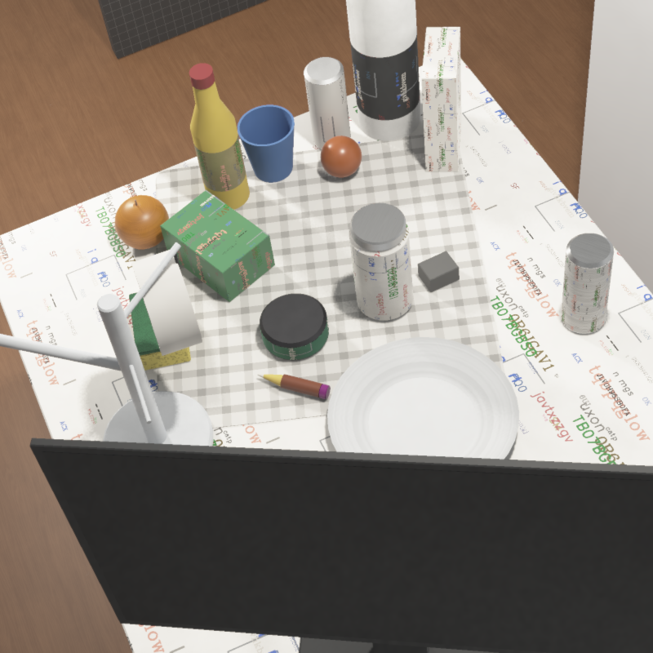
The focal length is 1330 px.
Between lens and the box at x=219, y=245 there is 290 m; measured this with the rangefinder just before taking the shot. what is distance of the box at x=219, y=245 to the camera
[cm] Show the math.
290 m can't be right, so I'll go by the picture.
Actual span ≈ 9.8 cm
Endpoints: (194, 274), (240, 215)
Span in the image = √((240 - 194)² + (274 - 215)²) = 75 px
Depth = focal length × actual span / span in the image = 1330 × 9.8 / 75 = 173.8 cm
